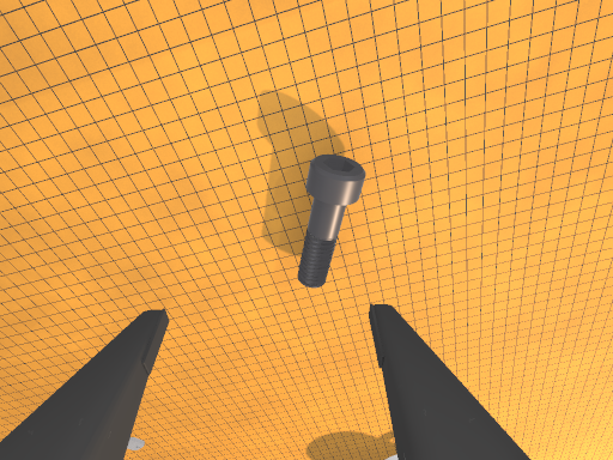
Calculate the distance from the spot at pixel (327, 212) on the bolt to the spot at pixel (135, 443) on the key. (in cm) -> 35.2 centimetres
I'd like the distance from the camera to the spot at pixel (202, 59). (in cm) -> 17.4 centimetres
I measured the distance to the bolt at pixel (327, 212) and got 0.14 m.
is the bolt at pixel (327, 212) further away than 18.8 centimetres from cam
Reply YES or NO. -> NO
